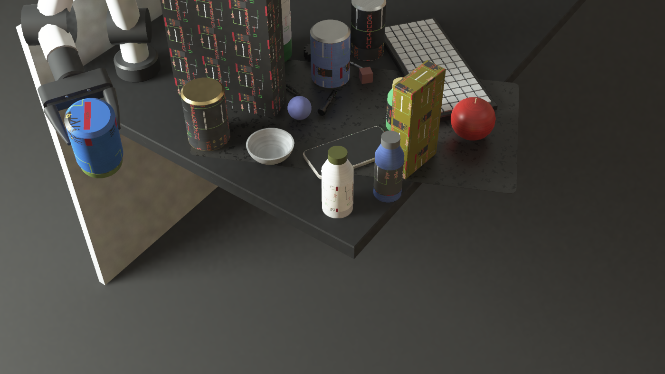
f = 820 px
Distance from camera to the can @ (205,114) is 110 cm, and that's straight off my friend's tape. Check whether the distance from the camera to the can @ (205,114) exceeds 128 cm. No
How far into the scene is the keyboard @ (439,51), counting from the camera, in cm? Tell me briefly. 130 cm from the camera.
